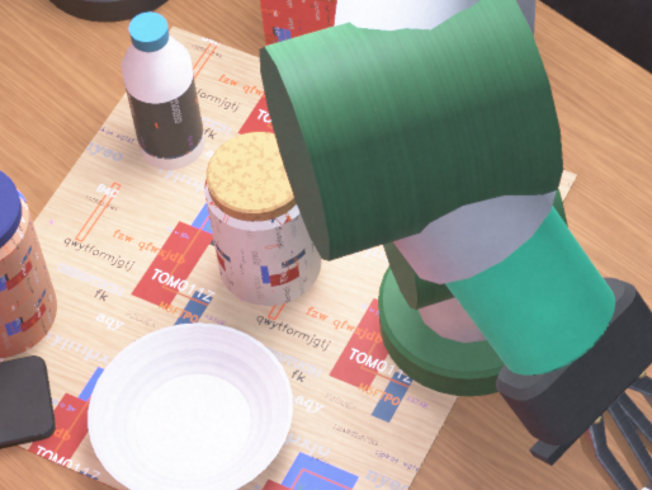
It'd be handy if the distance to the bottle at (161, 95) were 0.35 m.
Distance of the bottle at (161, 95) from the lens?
Close to 1.65 m.
